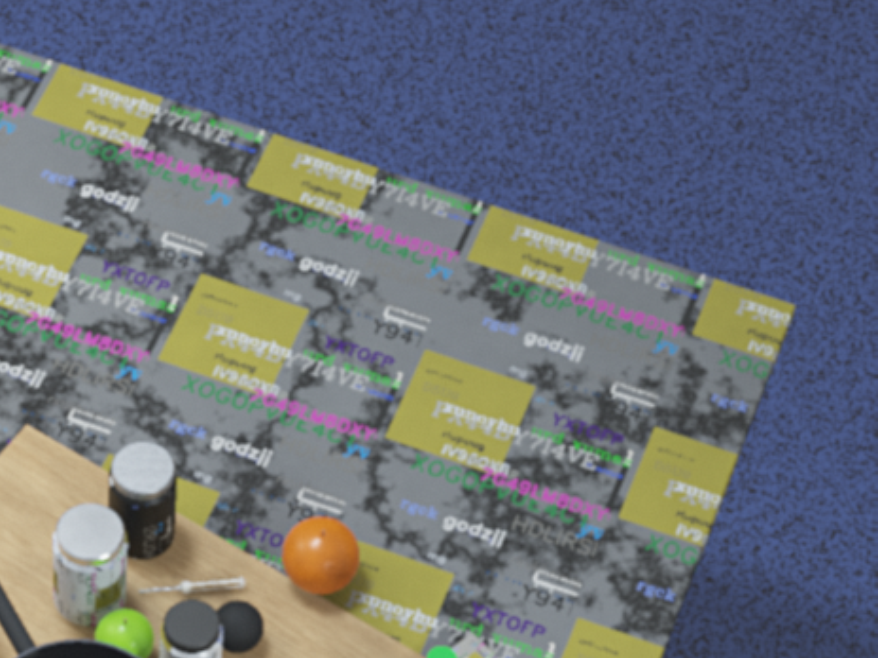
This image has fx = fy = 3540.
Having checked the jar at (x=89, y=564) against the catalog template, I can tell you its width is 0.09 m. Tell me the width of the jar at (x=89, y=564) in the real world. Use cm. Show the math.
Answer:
Physical span ≈ 9.0 cm (as stated)
Answer: 9.0 cm
